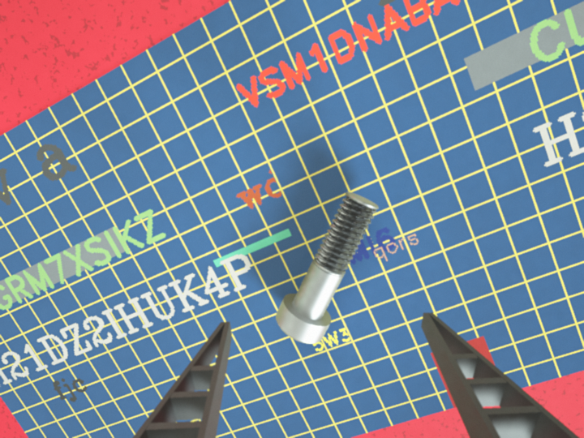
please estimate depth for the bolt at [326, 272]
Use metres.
0.153 m.
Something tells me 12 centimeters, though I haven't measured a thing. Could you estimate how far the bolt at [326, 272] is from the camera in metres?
0.153 m.
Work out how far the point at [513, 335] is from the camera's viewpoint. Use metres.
0.171 m.
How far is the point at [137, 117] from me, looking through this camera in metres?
0.167 m.
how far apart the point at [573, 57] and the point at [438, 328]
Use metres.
0.123 m.
